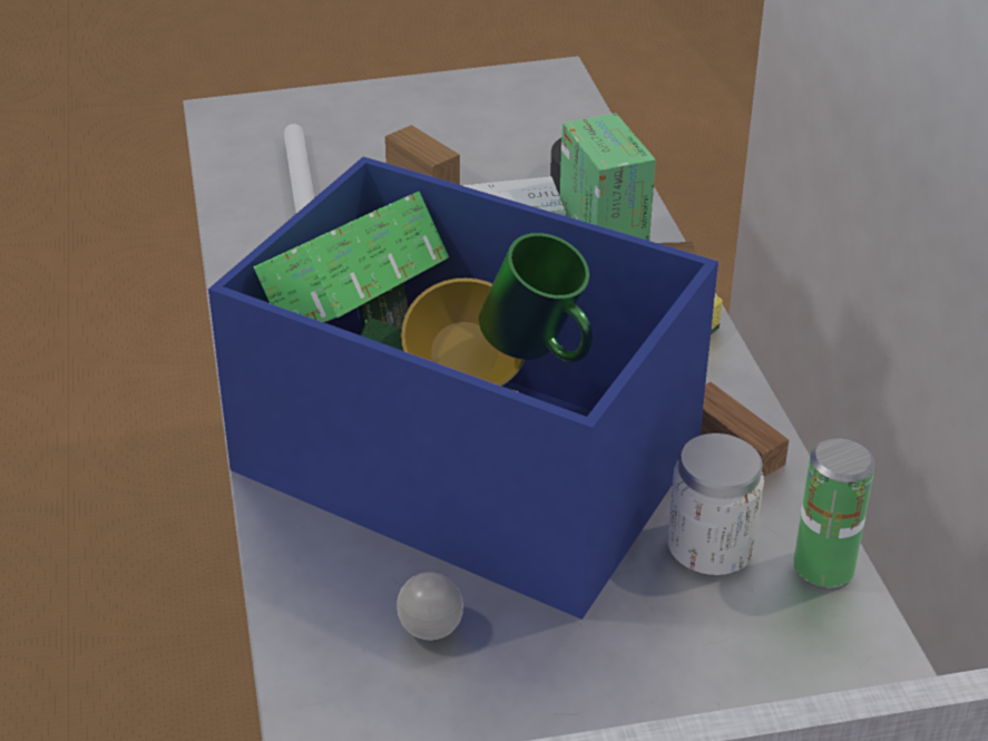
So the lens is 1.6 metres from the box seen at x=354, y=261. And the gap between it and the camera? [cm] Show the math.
Depth ≈ 160.0 cm (as stated)
There's nothing to calculate: the depth is 160.0 cm.
